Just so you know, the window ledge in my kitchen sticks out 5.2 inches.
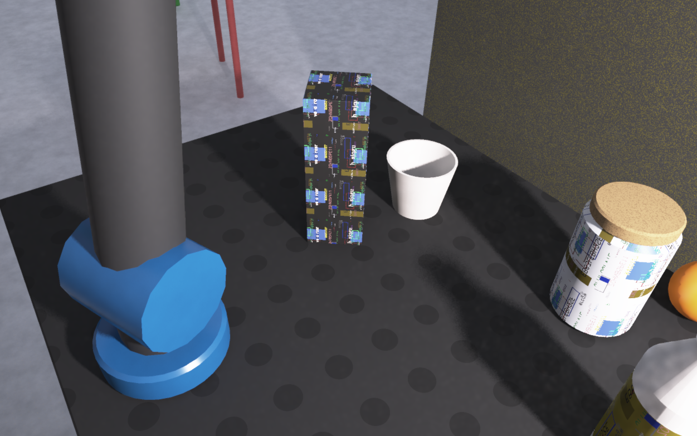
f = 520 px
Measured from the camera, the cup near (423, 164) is 28 inches away.
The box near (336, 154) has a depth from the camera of 22.1 inches.
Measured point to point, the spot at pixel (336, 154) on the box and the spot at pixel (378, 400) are 9.9 inches apart.
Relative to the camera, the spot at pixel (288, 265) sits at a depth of 24.3 inches.
